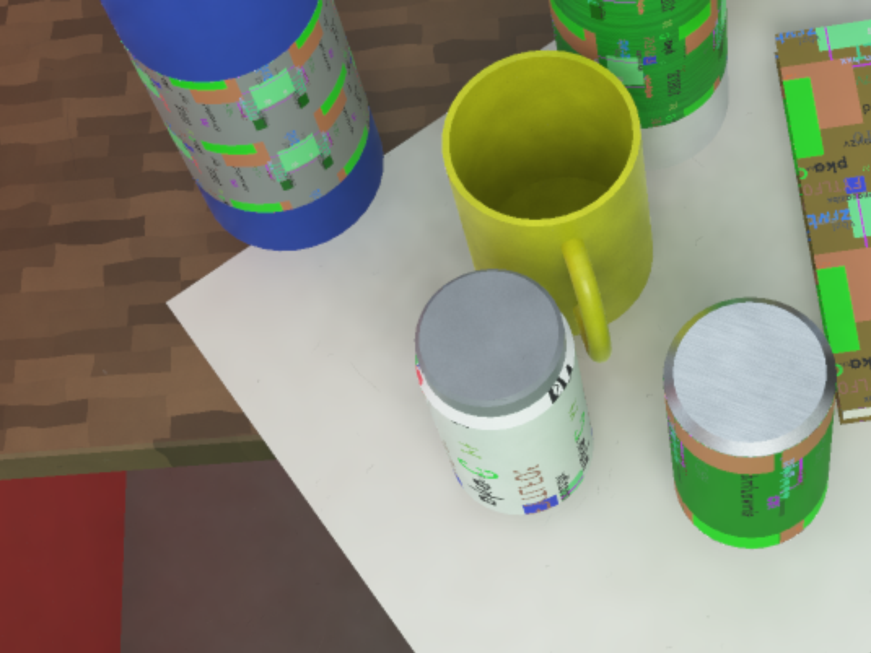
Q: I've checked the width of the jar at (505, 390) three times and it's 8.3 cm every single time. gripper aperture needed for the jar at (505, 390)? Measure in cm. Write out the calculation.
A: True span = 8.3 cm (from the question)
Answer: 8.3 cm
